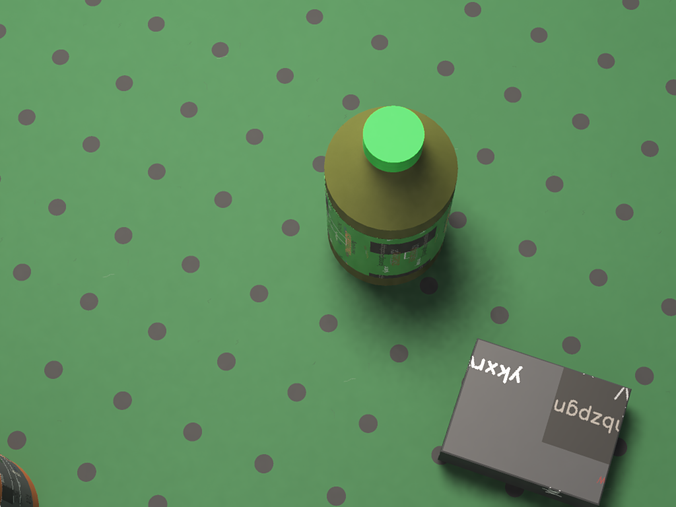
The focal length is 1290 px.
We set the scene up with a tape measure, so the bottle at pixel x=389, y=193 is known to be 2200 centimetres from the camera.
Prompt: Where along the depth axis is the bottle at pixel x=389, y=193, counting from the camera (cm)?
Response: 2200 centimetres can't be right. It looks like about 64.8 centimetres.

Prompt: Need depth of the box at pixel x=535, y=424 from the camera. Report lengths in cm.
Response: 70 centimetres

